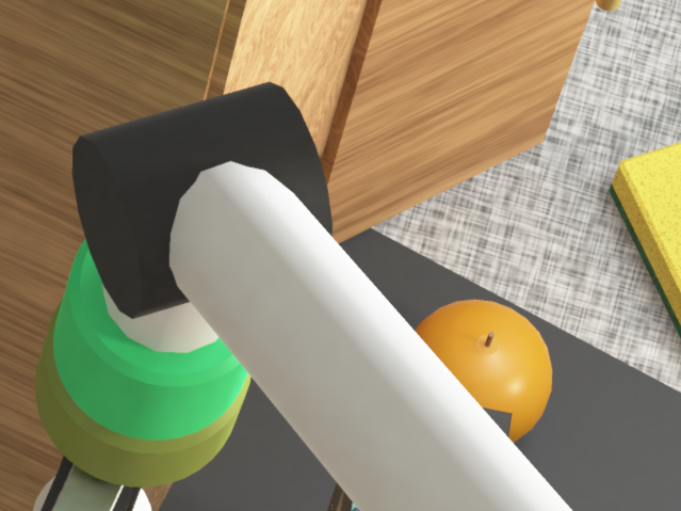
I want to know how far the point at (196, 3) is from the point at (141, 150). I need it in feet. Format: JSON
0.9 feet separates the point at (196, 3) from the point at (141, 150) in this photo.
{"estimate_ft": 0.9}
